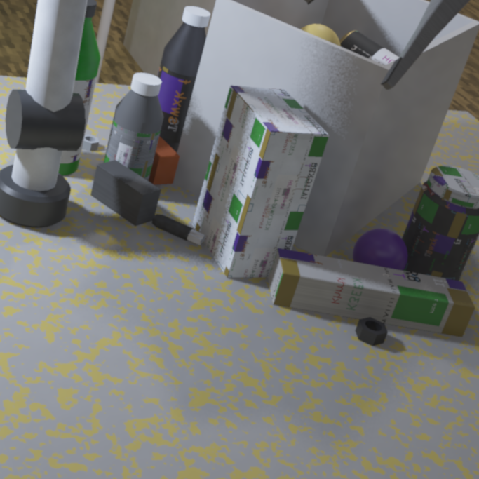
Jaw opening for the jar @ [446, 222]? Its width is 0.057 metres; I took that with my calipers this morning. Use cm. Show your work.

Real size = 5.7 cm (from the question)
So the width is 5.7 cm.
